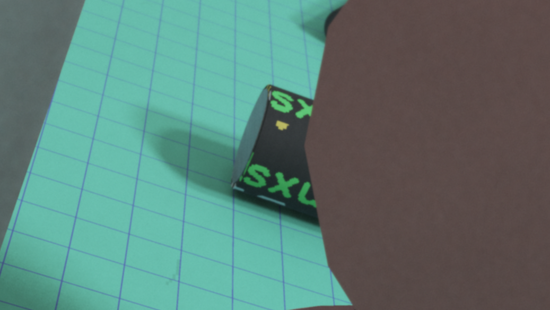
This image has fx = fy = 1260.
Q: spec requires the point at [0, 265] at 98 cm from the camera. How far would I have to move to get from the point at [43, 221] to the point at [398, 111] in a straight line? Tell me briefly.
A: 13.8 cm or so.
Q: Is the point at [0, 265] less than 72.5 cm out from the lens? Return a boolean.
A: true
